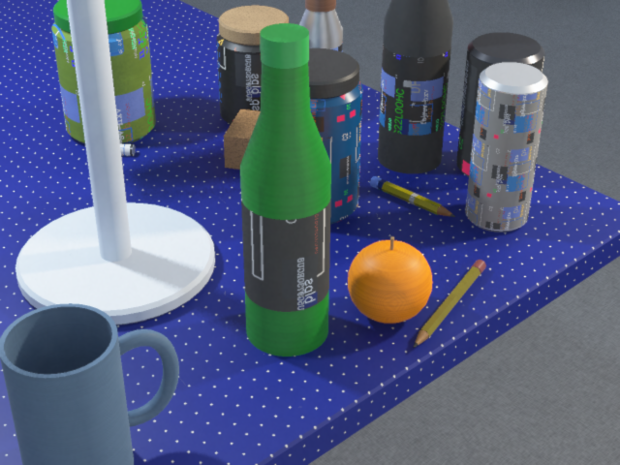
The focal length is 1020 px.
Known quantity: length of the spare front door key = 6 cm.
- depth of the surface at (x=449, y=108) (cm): 257
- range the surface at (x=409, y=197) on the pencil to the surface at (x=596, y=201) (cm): 17
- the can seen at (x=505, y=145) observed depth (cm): 81
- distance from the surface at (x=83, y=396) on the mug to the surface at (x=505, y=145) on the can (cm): 40
